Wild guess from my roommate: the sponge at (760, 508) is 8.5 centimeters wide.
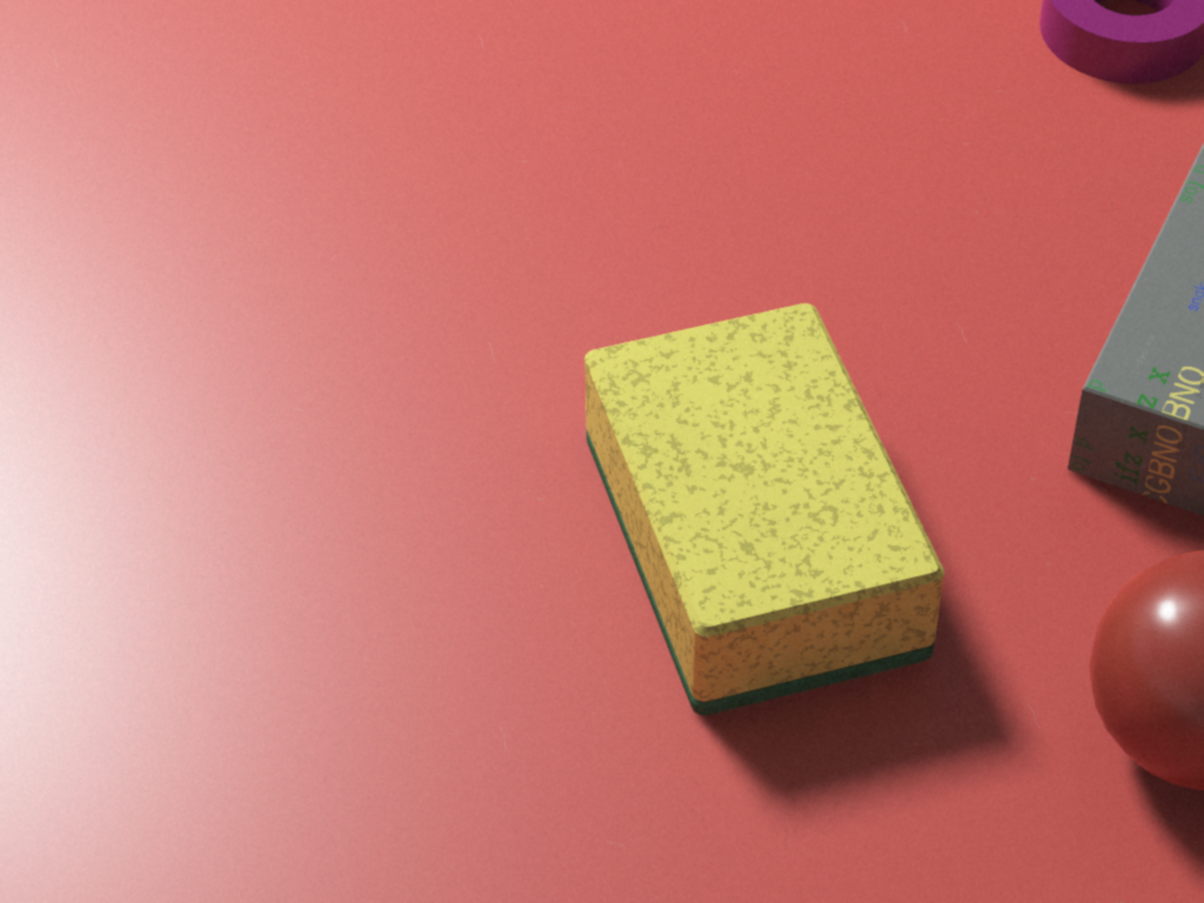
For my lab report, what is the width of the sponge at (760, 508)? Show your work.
Distance from the camera ~ 80.8 cm
Edge pixels: (631, 556), (887, 455)
Apparent span = sqrt((887 - 631)**2 + (556 - 455)**2) = 275 px
Focal length ~ 2750 px
True span = distance from the camera * apparent span / focal length = 80.8 * 275 / 2750 = 8.1 cm
